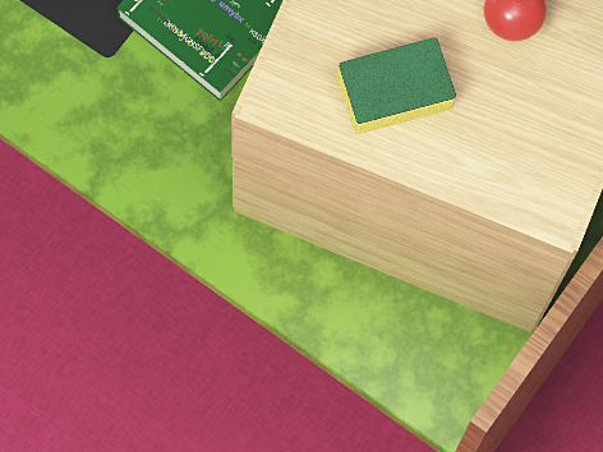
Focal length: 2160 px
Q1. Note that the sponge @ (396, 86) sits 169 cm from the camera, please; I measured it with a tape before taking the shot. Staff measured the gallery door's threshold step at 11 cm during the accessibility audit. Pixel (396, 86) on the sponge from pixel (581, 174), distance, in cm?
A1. 16 cm

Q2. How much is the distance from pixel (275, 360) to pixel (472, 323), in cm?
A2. 58 cm

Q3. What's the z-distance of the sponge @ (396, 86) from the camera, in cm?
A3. 169 cm

